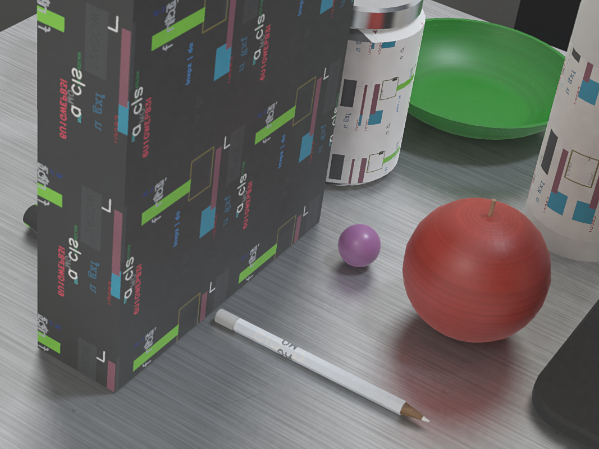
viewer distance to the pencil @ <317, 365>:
700 millimetres
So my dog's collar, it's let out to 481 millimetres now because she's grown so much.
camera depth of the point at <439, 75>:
972 millimetres
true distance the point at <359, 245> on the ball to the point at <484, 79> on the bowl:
260 millimetres
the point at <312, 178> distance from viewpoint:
776 millimetres
